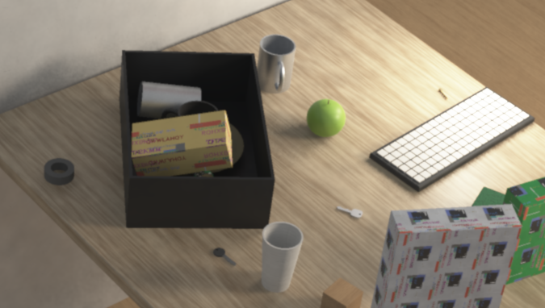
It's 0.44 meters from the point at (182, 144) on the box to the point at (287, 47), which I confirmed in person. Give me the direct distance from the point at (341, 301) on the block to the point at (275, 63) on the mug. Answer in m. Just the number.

0.61

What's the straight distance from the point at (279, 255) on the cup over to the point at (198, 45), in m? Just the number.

0.71

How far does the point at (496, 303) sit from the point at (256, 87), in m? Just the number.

0.64

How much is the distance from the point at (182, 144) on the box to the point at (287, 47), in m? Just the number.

0.44

